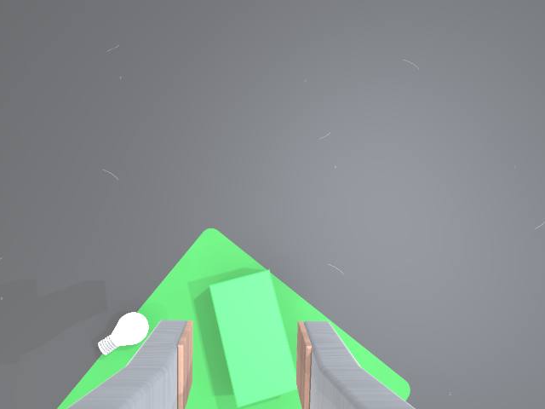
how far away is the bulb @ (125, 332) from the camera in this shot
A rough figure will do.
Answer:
29 cm
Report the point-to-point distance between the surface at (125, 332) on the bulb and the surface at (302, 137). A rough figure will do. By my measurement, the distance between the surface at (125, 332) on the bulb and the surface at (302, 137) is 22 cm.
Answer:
22 cm
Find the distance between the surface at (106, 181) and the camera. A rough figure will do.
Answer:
33 cm
